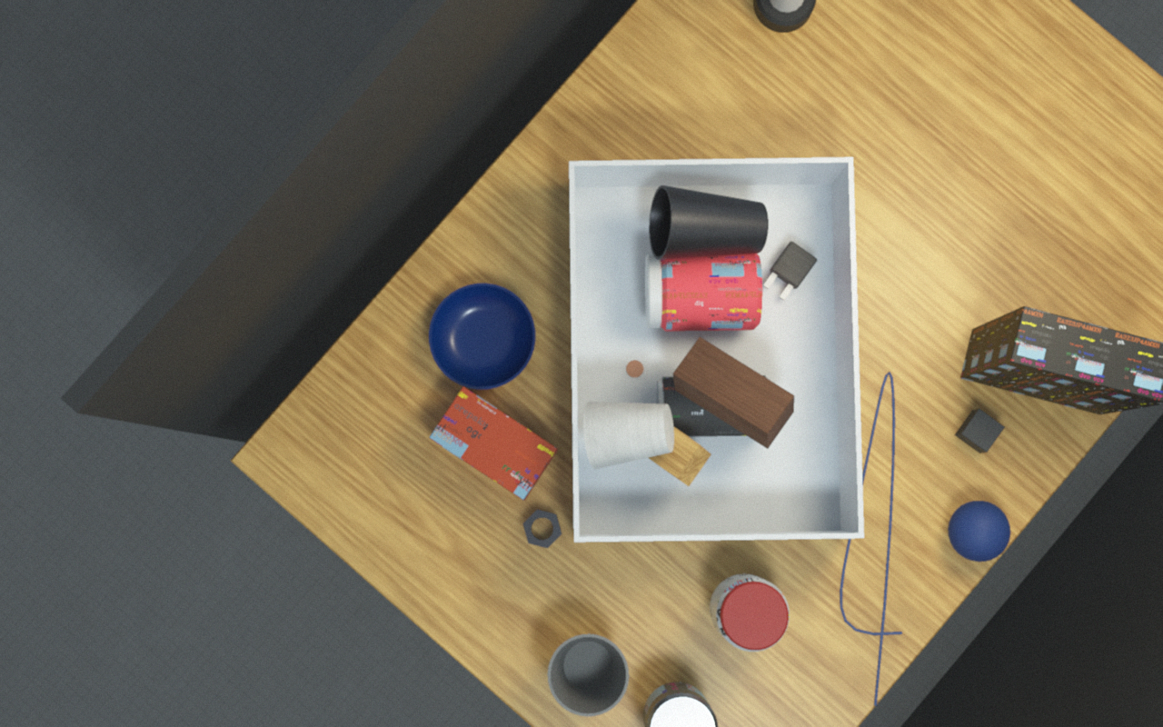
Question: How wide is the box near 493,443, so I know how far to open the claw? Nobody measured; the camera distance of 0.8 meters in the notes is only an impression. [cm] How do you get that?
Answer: Distance from the camera ≈ 171.4 cm
Opposite edges: (476, 469), (510, 418)
Size in pixels = √((510 − 476)² + (469 − 418)²) = 61 px
Focal length ≈ 1600 px
Actual size = distance from the camera × size in pixels ÷ focal length = 171.4 × 61 ÷ 1600 = 6.5 cm
